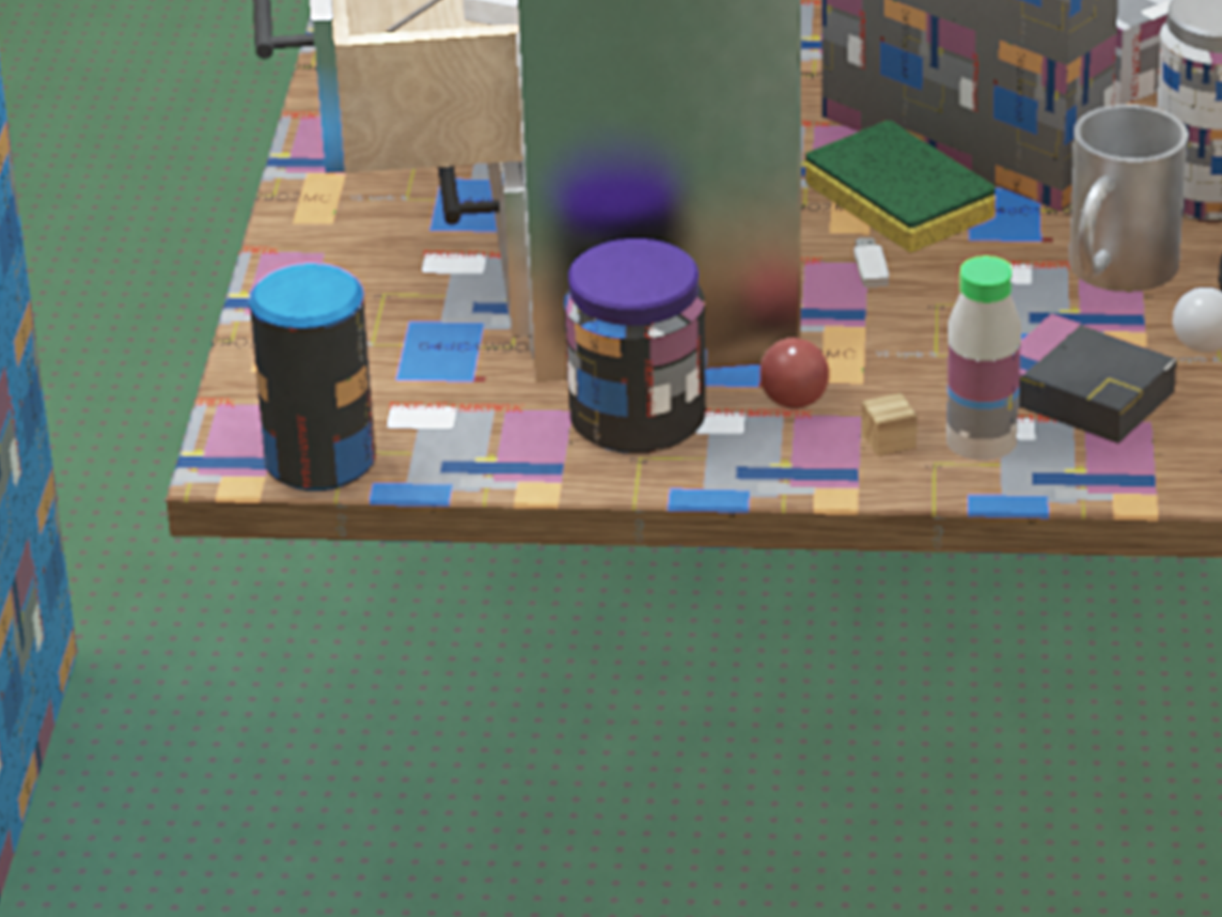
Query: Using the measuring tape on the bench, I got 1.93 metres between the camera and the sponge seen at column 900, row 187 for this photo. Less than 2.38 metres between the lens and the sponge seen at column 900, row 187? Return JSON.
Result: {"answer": true}
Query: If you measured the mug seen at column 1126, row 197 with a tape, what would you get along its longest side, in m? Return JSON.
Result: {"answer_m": 0.09}
